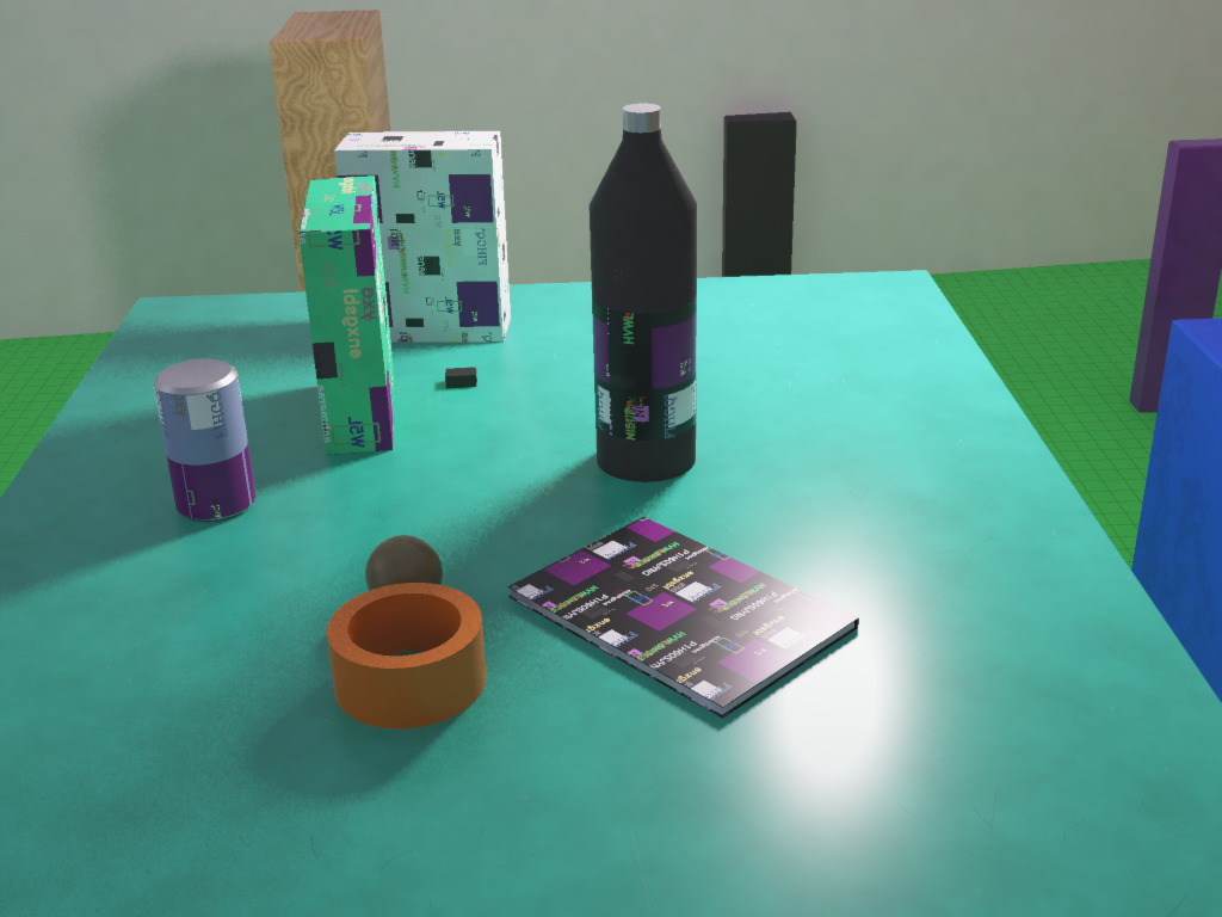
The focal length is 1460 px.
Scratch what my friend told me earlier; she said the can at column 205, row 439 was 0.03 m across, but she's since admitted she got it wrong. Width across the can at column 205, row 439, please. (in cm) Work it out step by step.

Distance from the camera: about 118.6 cm
Endpoints: (164, 447), (246, 433)
Size in the image = sqrt((246 - 164)^2 + (447 - 433)^2) = 83 px
Real size = distance from the camera * size in the image / focal length = 118.6 * 83 / 1460 = 6.7 cm
